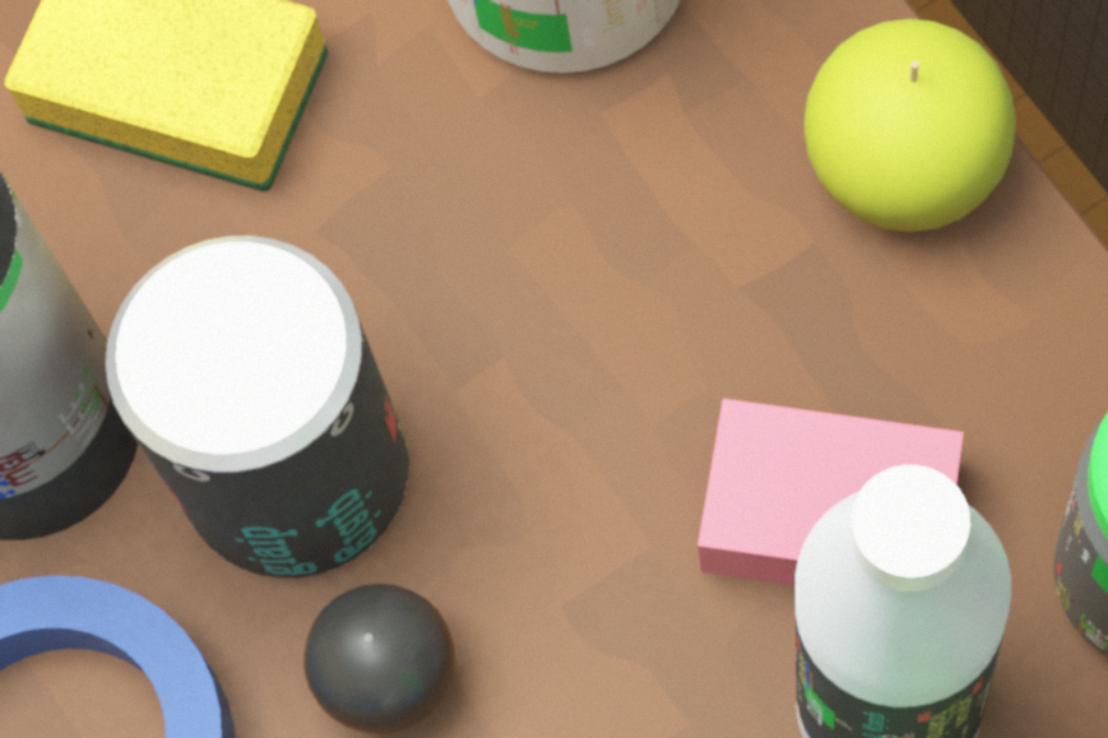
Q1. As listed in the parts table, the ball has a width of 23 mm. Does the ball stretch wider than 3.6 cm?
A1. No.

